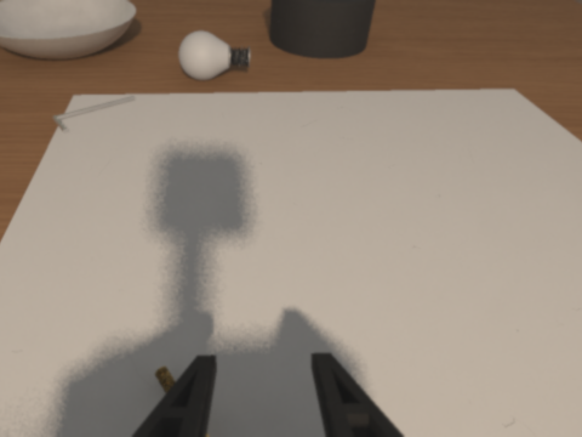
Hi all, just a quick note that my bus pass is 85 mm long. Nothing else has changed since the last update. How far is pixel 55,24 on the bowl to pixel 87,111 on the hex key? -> 184 mm
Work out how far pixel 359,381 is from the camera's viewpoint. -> 155 mm
